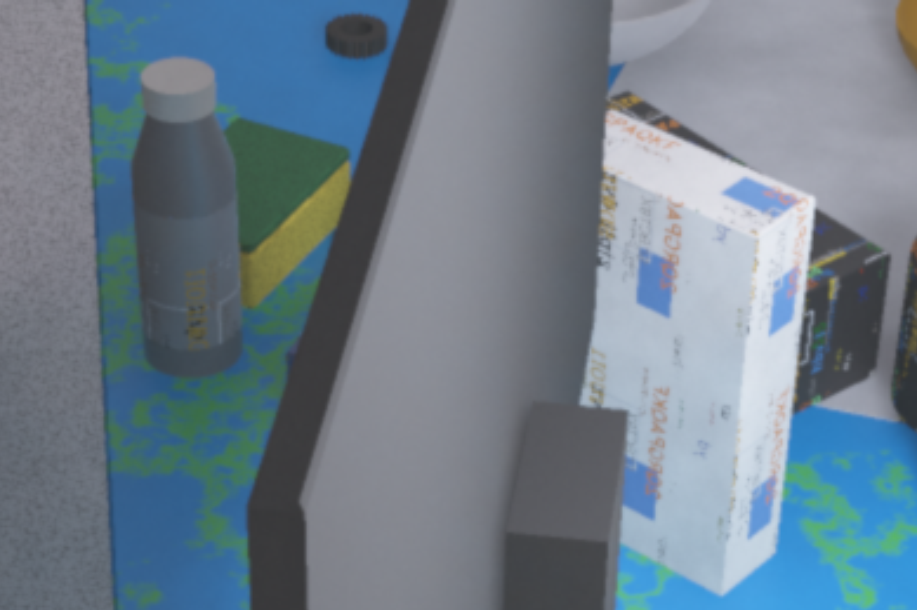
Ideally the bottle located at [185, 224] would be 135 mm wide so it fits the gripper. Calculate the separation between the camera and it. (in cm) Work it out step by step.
Physical size ≈ 4.2 cm
Endpoints: (136, 221), (237, 215)
Apparent size = sqrt((237 - 136)^2 + (221 - 215)^2) = 101 px
Focal length ≈ 2770 px
Distance = focal length * physical size / apparent size = 2770 * 4.2 / 101 = 115.2 cm
